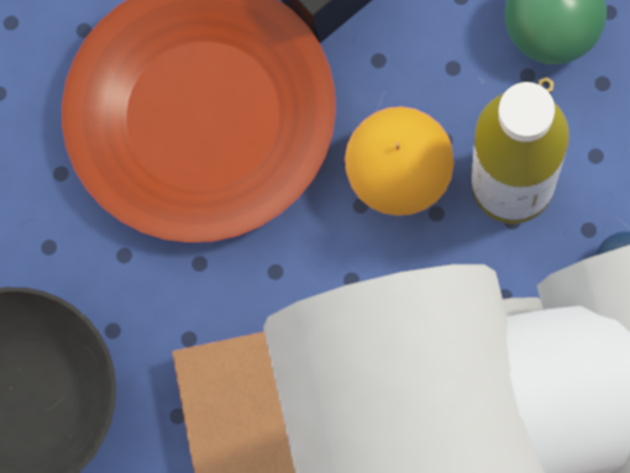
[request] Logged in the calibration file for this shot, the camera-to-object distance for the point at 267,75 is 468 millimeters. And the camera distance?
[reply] 468 millimeters.
